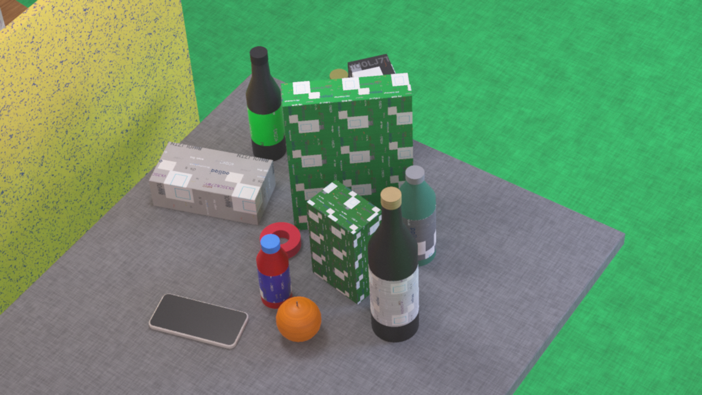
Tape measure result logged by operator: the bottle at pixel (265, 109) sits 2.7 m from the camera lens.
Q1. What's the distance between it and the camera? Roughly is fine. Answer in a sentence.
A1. No need to estimate: it's 2.7 m.

